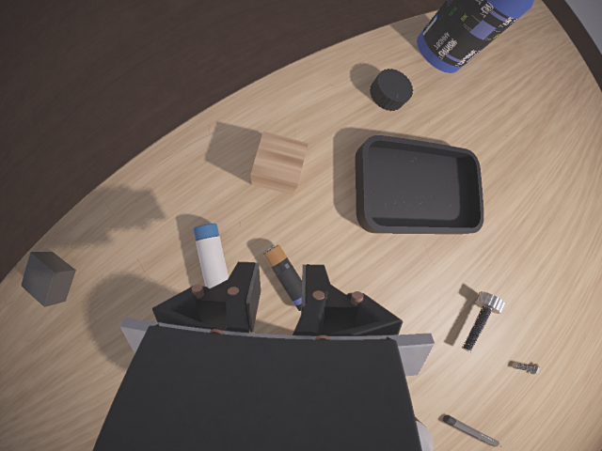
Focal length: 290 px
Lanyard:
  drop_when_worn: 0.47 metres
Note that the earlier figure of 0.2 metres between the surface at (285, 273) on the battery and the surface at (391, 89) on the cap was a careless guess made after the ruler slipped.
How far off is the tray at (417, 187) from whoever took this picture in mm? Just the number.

237

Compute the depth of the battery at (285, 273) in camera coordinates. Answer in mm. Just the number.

205

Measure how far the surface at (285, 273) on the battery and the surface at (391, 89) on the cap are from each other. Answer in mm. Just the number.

175

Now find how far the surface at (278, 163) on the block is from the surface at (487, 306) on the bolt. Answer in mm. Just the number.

221

